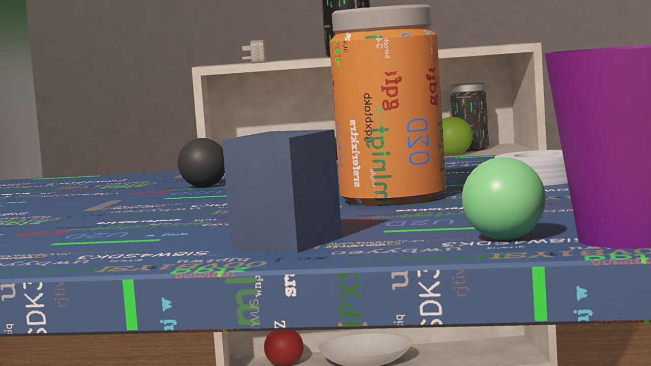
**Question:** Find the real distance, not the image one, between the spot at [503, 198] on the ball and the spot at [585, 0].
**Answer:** roughly 328.3cm

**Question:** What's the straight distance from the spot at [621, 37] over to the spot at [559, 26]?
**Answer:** Straight line: 22.1cm.

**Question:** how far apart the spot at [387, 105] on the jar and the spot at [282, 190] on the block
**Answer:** approx 16.8cm

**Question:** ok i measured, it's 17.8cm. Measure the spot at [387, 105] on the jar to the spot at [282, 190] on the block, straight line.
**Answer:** 17.8cm, as you mentioned.

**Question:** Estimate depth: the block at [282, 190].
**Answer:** That's 67.7cm.

